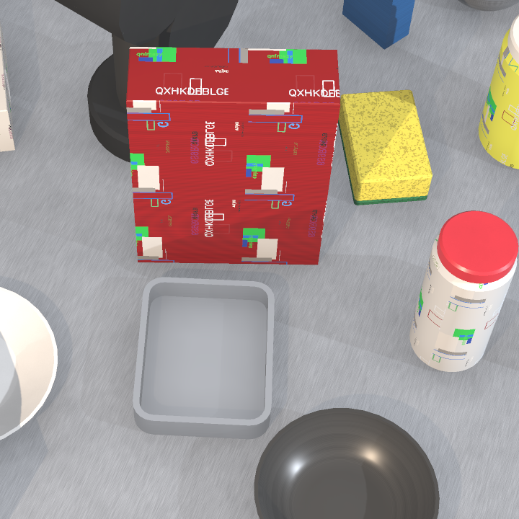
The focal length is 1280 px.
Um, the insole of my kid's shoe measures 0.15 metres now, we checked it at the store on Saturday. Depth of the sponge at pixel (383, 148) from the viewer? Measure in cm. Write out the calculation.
Actual span ~ 11.0 cm
Opposite edges: (374, 92), (395, 202)
Apparent span = sqrt((395 - 374)**2 + (202 - 92)**2) = 112 px
Distance from the camera = focal length * actual span / apparent span = 1280 * 11.0 / 112 = 125.7 cm
